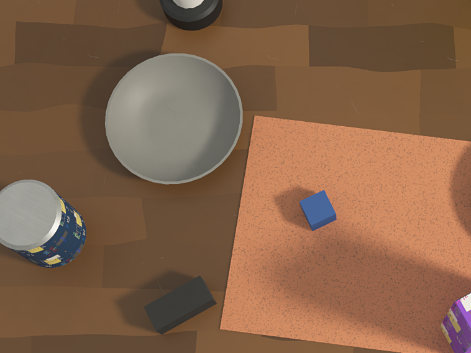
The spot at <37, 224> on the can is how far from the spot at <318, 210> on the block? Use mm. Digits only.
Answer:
294
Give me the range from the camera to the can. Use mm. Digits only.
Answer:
1072
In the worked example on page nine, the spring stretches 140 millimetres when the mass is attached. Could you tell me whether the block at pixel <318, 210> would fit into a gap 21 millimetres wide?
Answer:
No.
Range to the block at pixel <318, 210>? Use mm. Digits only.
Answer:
1154
